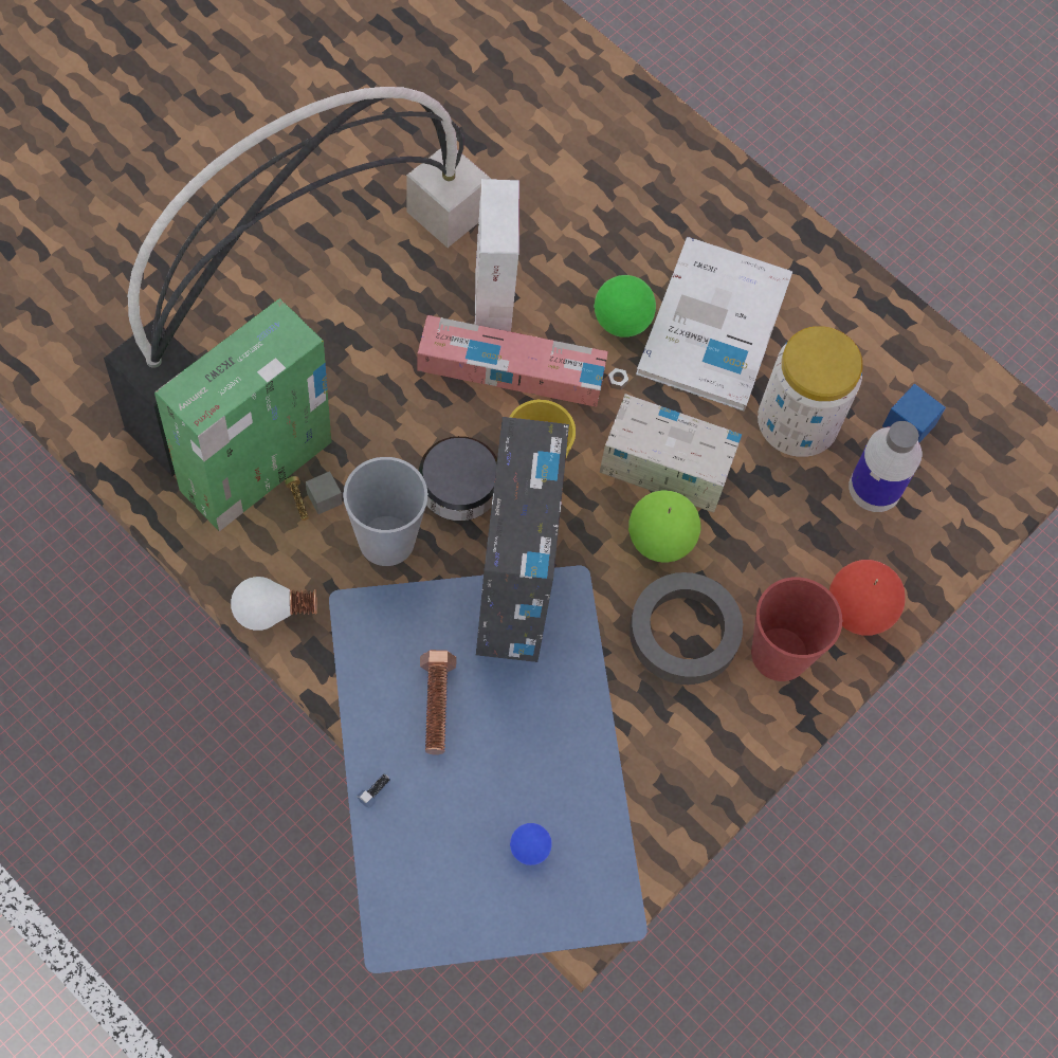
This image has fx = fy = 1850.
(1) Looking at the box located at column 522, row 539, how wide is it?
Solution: around 6 cm
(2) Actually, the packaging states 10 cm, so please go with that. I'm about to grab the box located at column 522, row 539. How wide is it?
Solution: 10 cm
